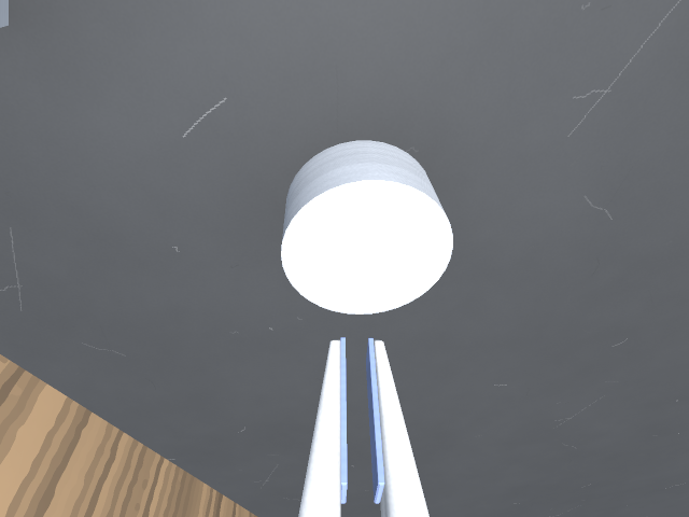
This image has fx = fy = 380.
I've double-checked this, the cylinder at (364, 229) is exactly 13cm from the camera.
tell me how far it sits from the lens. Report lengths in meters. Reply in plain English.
The camera is separated from the cylinder at (364, 229) by 0.13 m.

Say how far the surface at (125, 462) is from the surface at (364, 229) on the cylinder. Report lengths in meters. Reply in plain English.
The segment joining the surface at (364, 229) on the cylinder and the surface at (125, 462) has a length of 0.832 m.

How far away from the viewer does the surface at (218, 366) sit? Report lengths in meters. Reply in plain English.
The depth of the surface at (218, 366) is 0.225 m.

